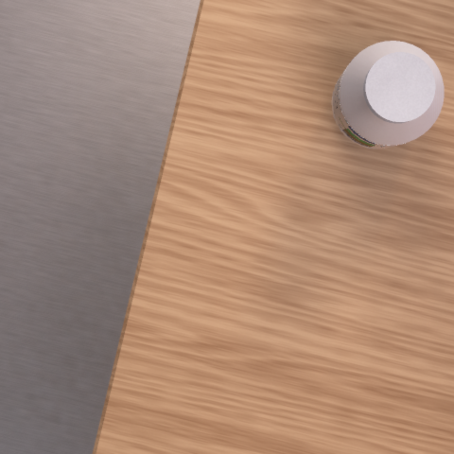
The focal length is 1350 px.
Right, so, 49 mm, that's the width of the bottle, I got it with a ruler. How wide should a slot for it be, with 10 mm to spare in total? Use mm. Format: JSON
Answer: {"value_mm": 59}
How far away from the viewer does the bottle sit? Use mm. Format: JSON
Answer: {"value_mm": 616}
